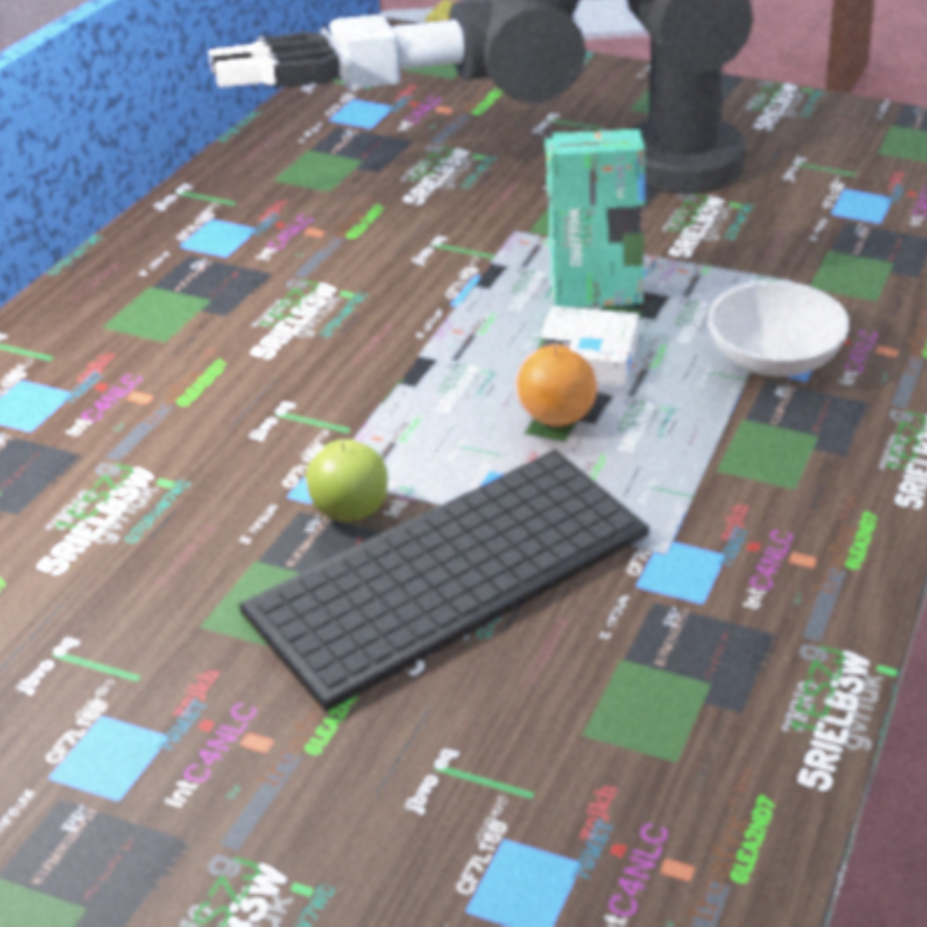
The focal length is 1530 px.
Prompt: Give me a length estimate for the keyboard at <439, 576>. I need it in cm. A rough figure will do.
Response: approximately 30 centimeters

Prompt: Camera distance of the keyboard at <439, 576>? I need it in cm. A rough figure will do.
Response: approximately 119 centimeters

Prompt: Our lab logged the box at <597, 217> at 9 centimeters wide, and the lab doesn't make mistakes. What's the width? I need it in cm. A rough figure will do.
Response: 9 centimeters

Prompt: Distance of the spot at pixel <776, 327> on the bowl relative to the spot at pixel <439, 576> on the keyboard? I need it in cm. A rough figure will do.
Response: approximately 48 centimeters

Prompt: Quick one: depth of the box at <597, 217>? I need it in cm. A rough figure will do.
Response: approximately 151 centimeters

